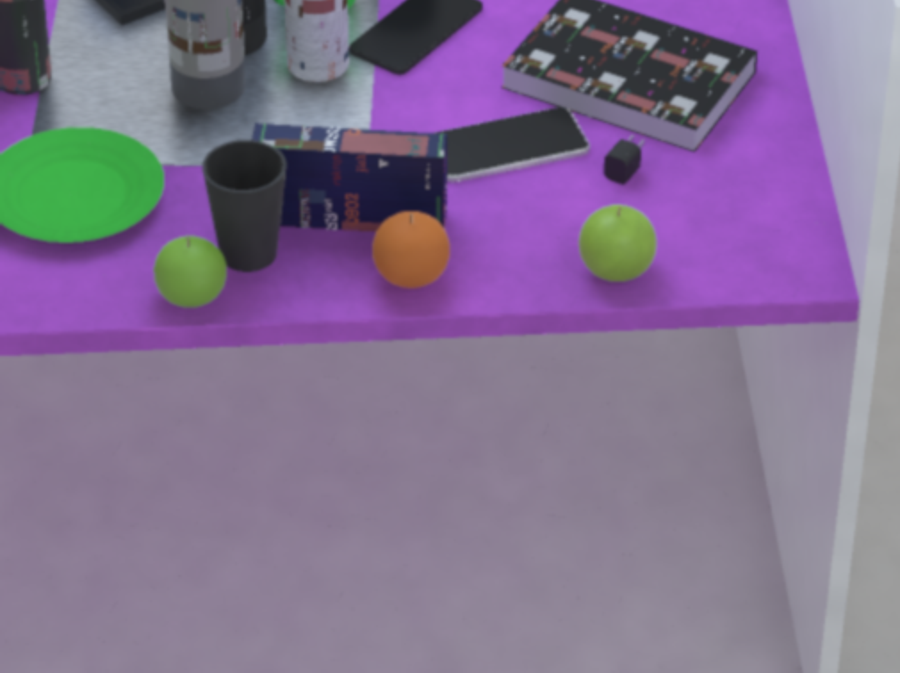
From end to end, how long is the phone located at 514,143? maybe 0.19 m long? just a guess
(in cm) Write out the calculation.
Distance ≈ 325.5 cm
Endpoints: (447, 156), (580, 129)
Size in pixels = √((580 − 447)² + (156 − 129)²) = 136 px
Focal length ≈ 3240 px
Physical size = distance × size in pixels ÷ focal length = 325.5 × 136 ÷ 3240 = 13.7 cm
